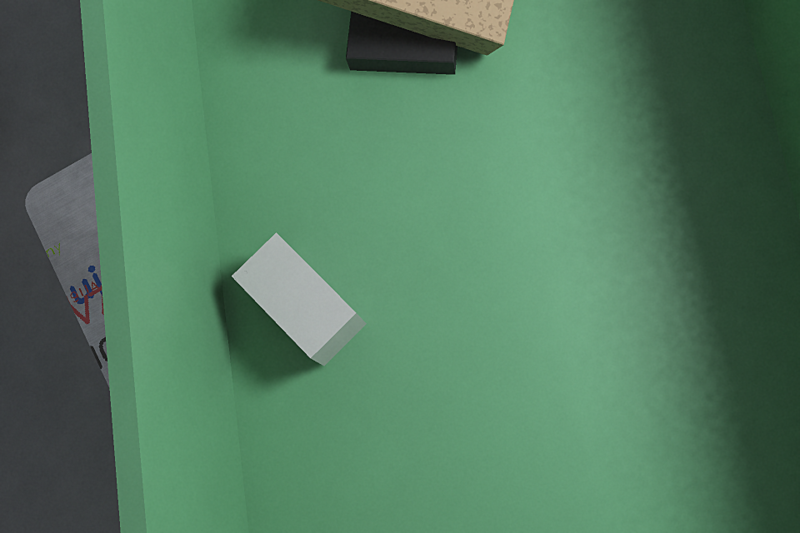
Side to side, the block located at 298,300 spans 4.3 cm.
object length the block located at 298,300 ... 8.9 cm
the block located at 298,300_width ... 4.3 cm
